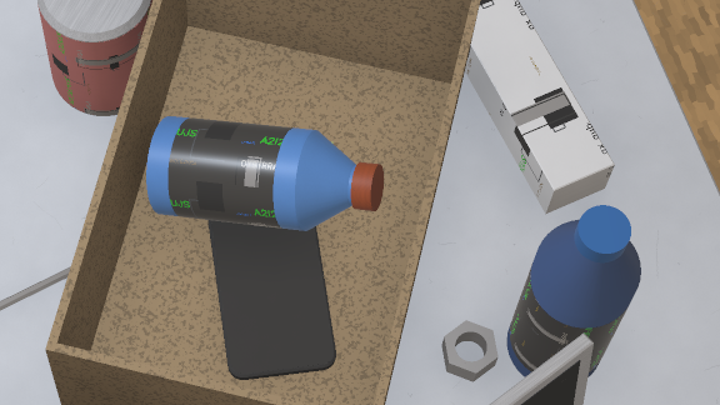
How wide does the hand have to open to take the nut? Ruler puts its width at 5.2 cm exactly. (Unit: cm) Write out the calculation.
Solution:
Physical span ≈ 5.2 cm (as stated)
Answer: 5.2 cm
